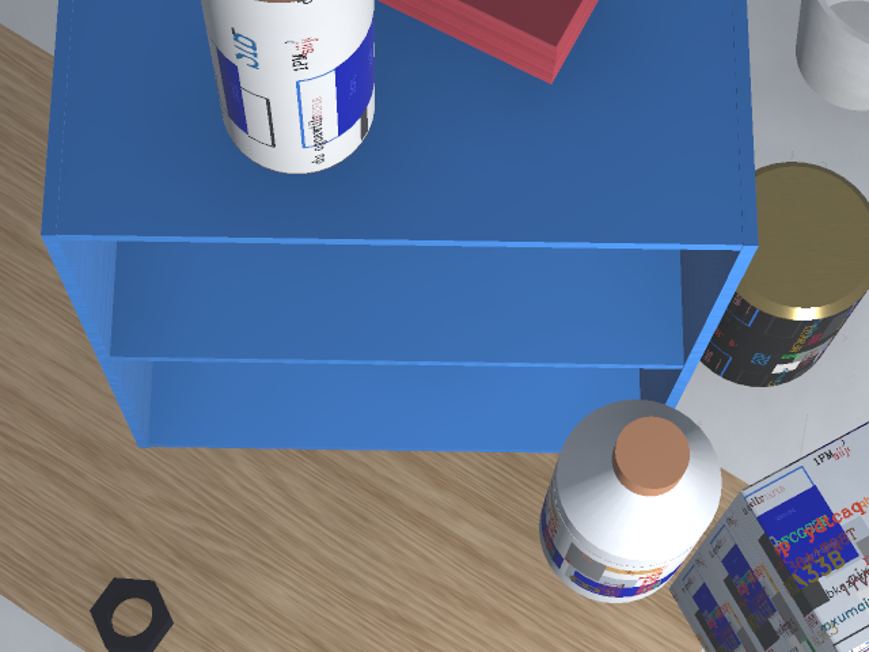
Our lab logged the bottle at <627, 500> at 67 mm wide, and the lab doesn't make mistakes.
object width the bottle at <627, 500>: 67 mm.
